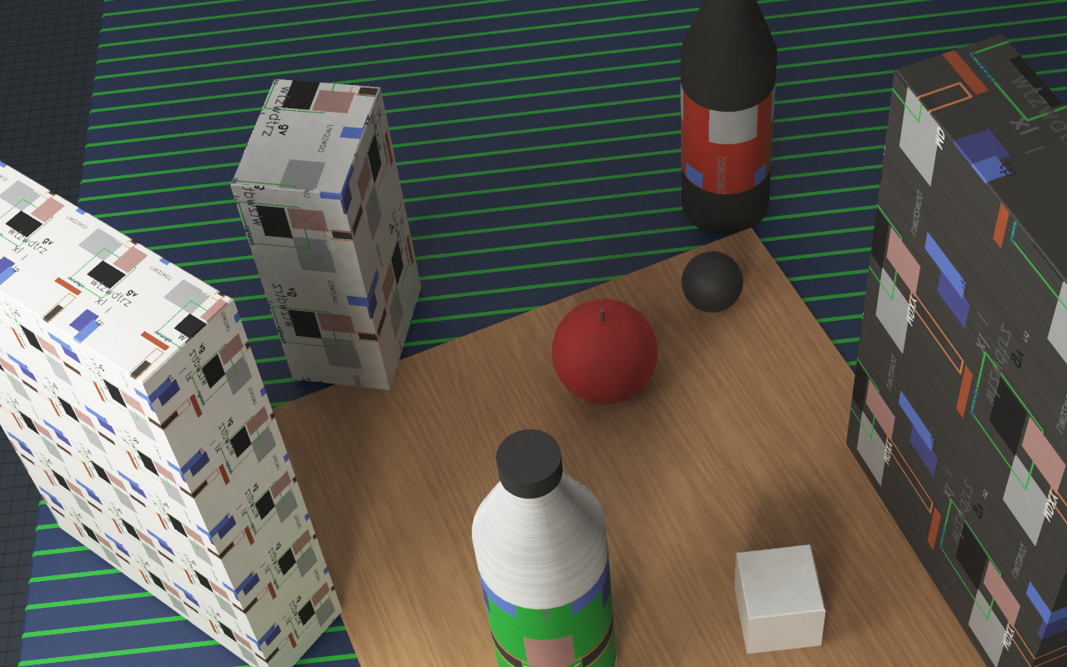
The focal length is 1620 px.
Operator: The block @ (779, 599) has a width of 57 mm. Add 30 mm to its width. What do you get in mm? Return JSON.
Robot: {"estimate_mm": 87}
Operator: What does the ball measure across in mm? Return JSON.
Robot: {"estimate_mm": 49}
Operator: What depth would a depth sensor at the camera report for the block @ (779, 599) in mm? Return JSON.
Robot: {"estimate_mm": 1104}
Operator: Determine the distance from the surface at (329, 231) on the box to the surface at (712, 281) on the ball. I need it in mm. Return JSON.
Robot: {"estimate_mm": 319}
